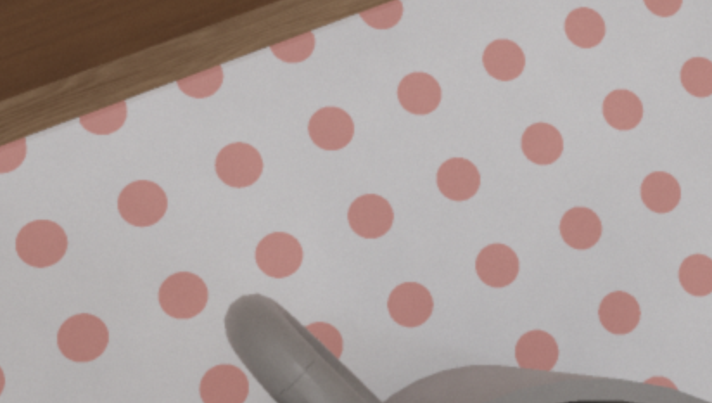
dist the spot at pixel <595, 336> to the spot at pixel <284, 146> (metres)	0.099
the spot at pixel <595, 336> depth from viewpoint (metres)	0.223
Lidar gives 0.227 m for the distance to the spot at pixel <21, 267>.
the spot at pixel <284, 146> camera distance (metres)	0.232
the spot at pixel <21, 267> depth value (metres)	0.227
